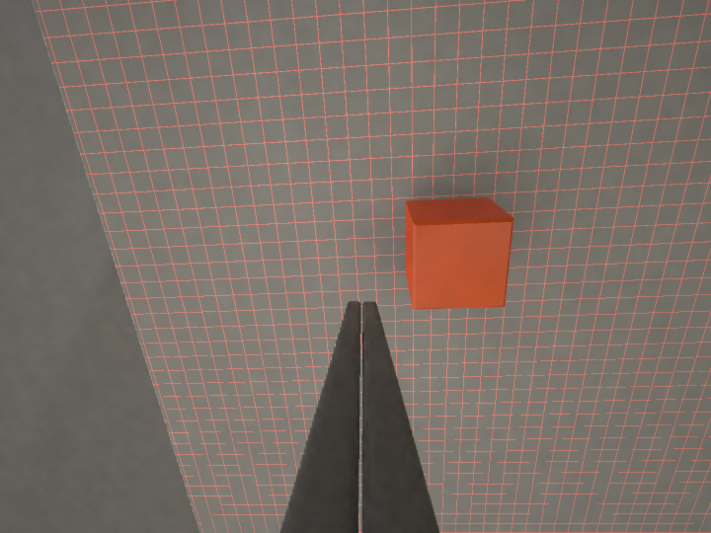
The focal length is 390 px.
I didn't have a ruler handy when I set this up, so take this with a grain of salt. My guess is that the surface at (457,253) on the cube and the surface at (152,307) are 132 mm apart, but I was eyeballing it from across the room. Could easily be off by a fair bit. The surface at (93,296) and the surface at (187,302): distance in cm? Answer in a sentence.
A straight line from the surface at (93,296) to the surface at (187,302) would be 113.9 cm long.
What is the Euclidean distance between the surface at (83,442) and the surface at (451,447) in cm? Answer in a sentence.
As the crow flies, the surface at (83,442) to the surface at (451,447) is 157.9 cm.
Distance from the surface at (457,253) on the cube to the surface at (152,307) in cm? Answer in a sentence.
As the crow flies, the surface at (457,253) on the cube to the surface at (152,307) is 16.6 cm.
